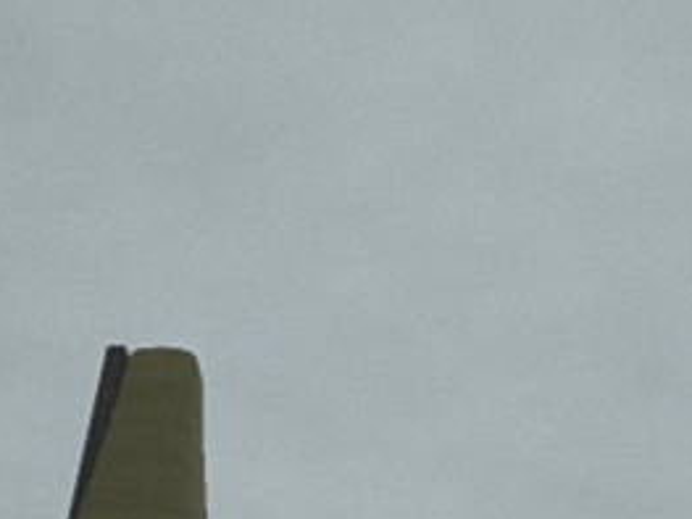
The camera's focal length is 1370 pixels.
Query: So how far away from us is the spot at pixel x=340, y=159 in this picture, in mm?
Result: 279
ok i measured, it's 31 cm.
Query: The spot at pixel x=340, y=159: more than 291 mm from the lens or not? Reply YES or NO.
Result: YES
